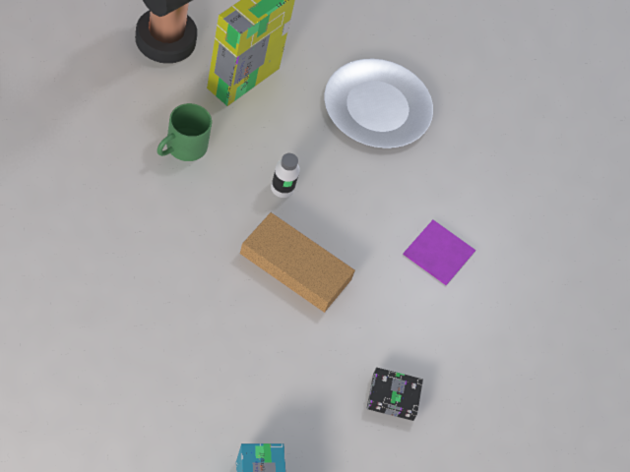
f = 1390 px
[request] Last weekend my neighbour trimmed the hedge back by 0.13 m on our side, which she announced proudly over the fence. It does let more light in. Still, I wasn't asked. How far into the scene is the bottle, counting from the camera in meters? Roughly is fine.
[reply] 2.5
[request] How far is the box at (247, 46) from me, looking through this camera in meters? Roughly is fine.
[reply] 2.5
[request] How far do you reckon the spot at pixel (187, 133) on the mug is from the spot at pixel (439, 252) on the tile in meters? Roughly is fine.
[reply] 0.5
